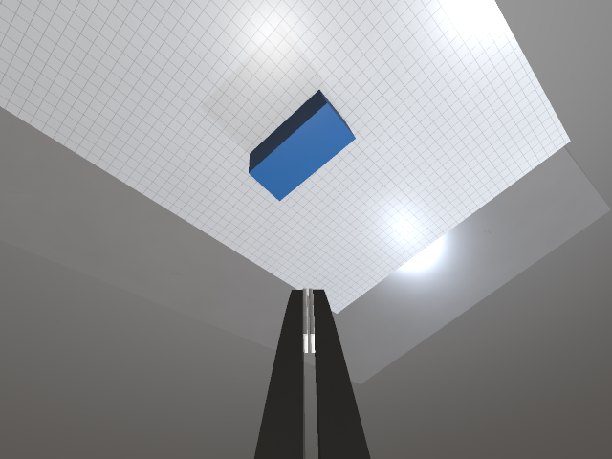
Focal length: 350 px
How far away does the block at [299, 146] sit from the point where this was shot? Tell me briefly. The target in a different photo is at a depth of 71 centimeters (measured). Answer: The camera sees the block at [299, 146] at a depth of 32.6 centimeters.
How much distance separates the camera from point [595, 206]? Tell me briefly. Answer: The range from the camera to point [595, 206] is 47.2 centimeters.
